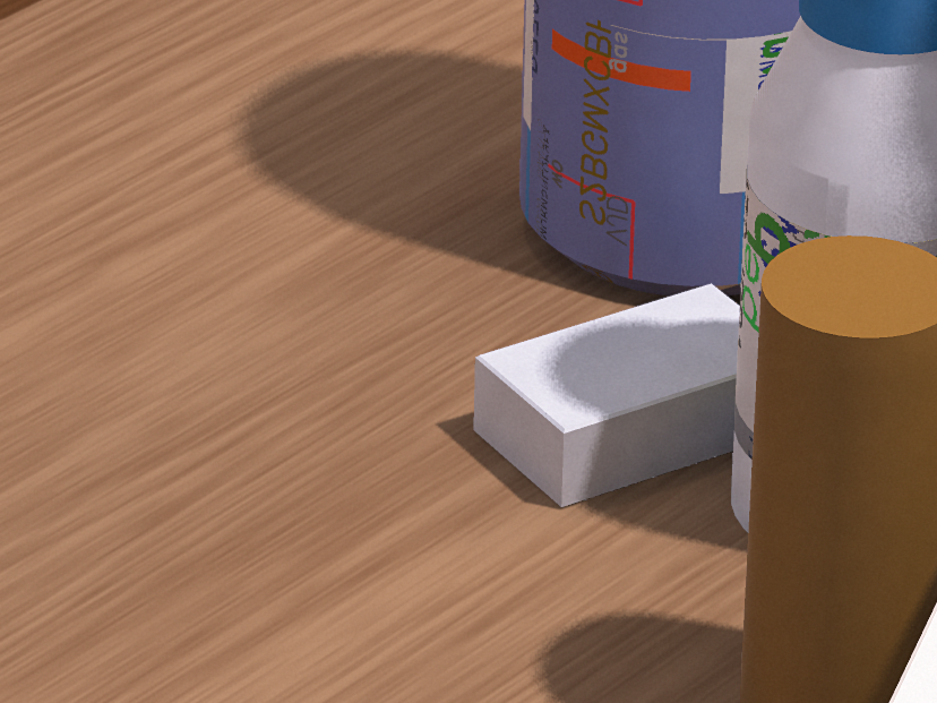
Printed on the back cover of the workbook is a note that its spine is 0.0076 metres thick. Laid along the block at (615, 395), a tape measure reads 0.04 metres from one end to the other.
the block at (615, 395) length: 0.04 metres
